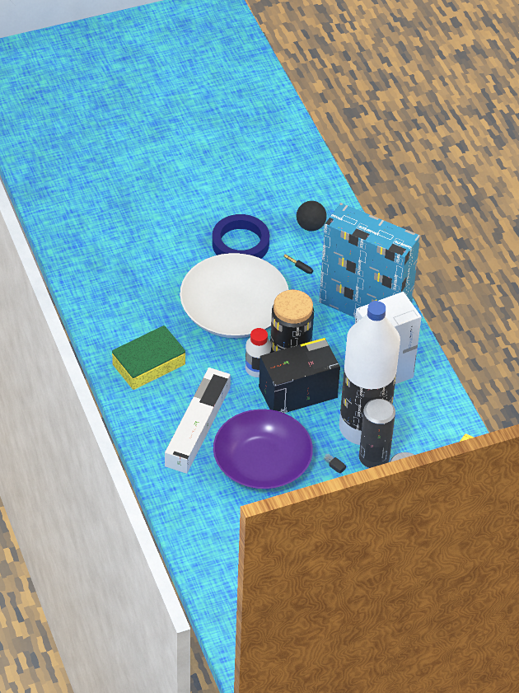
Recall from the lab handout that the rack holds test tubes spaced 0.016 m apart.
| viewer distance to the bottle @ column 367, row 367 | 3.53 m. |
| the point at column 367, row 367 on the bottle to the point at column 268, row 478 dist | 0.27 m. |
